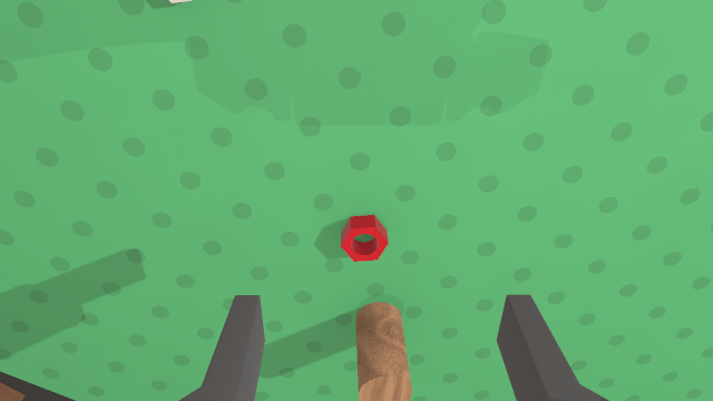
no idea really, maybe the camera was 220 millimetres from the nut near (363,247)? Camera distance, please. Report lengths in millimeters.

246 millimetres

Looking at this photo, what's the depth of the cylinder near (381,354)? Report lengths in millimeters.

242 millimetres

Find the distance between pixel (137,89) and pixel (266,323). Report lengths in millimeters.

138 millimetres

